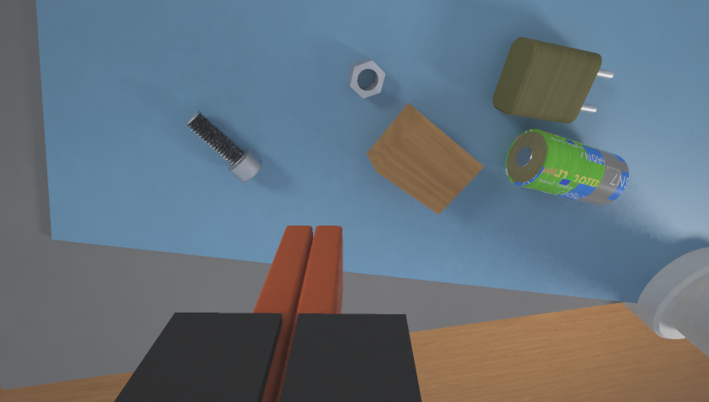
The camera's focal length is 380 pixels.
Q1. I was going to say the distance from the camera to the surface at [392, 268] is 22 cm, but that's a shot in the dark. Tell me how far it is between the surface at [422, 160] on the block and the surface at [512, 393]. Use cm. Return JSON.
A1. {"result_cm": 181.3}

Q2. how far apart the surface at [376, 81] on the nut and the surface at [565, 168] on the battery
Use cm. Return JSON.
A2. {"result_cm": 11.3}

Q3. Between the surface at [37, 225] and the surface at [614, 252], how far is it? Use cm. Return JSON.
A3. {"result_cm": 38.5}

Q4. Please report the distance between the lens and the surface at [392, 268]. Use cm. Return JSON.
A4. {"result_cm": 26.2}

